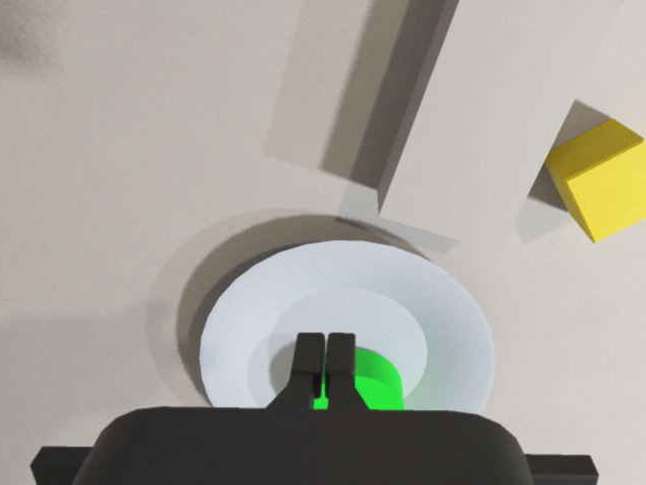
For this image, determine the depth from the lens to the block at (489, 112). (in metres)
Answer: 0.237 meters
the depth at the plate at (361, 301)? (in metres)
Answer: 0.316 meters
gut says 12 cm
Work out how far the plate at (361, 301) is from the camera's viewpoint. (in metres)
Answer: 0.316 meters
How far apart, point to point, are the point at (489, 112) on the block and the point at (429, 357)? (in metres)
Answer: 0.151 meters
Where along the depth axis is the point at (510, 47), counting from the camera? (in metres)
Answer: 0.225 meters
